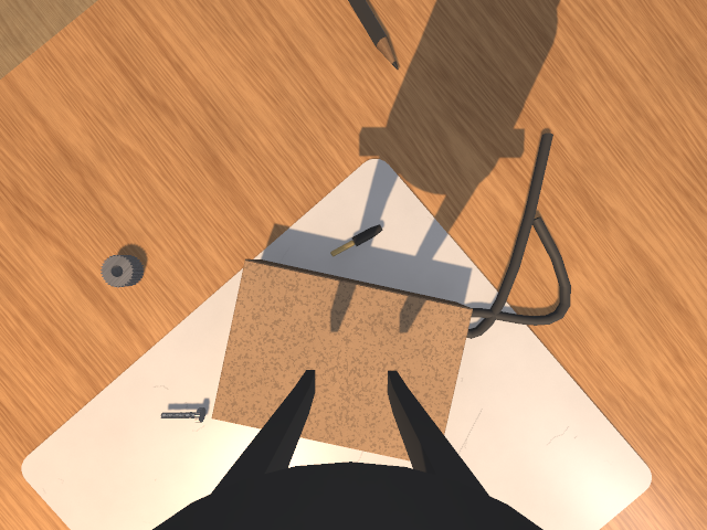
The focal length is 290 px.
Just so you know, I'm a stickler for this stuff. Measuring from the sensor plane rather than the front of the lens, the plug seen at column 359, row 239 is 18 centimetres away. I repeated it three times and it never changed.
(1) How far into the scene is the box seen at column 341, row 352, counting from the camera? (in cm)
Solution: 16 centimetres
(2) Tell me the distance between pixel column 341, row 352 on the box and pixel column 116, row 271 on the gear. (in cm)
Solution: 15.4 centimetres
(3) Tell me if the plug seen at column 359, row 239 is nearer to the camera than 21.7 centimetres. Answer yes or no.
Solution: yes
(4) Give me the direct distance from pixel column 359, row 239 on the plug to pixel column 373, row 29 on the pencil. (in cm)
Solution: 13 centimetres
